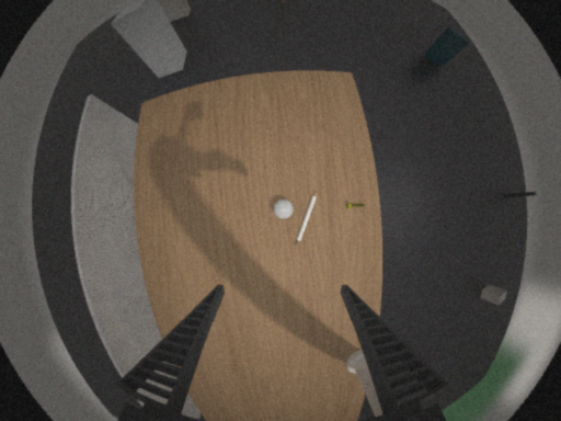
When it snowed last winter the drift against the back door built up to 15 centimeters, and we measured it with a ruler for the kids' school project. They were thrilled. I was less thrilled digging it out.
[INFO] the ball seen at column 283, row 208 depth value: 37.6 centimeters
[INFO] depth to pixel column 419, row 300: 131.7 centimeters
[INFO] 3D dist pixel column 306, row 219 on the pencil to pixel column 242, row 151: 20.7 centimeters
